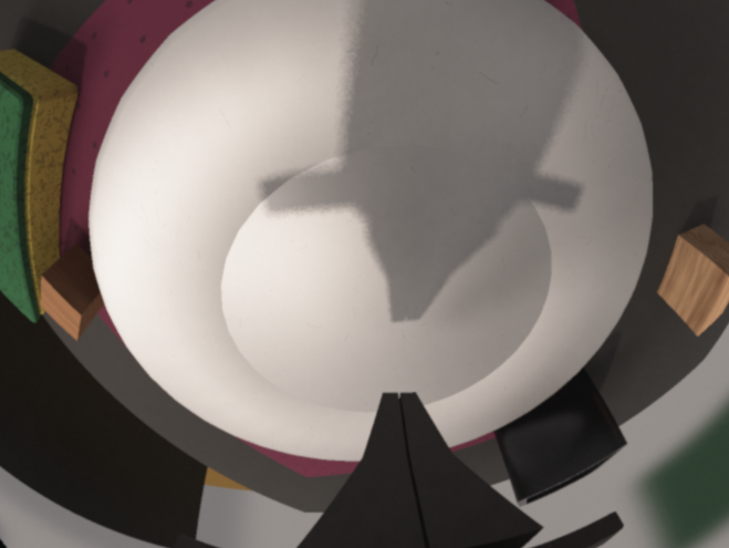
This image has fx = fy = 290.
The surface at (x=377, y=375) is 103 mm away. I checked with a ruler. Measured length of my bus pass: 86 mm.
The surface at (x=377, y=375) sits 103 mm from the camera.
